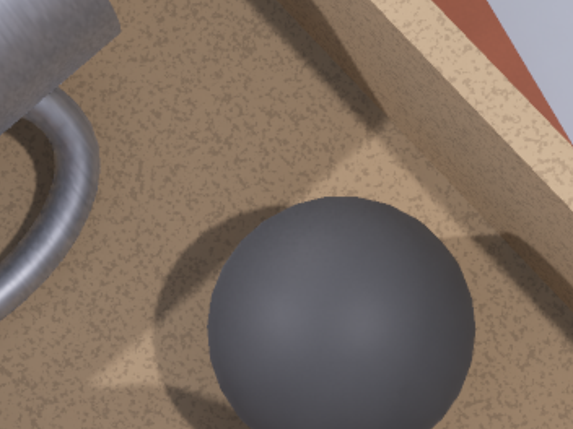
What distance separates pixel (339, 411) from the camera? Around 643 millimetres
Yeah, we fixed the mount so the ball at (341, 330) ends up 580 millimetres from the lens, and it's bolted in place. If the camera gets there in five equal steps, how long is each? 116 millimetres
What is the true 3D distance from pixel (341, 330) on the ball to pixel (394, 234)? Around 23 millimetres
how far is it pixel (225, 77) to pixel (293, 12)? Around 19 millimetres
